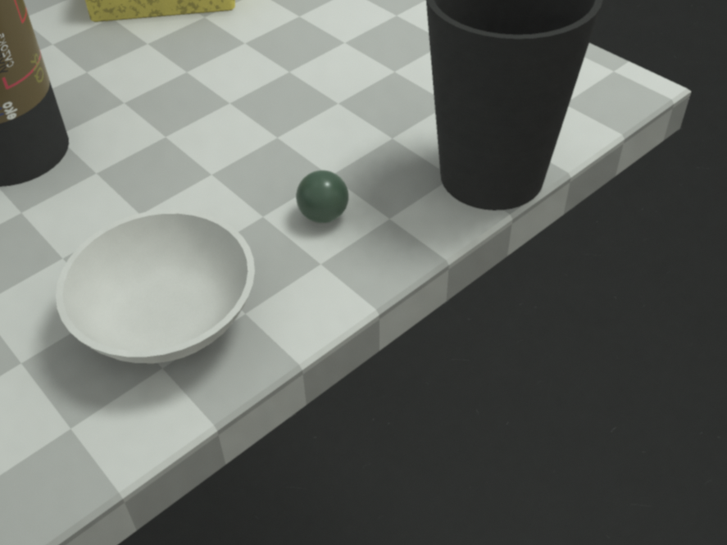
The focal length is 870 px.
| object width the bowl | 8.4 cm |
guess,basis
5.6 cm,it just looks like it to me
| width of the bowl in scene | 8.4 cm |
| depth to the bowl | 40.1 cm |
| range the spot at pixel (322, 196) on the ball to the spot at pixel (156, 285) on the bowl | 8.8 cm |
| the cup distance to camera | 36.1 cm |
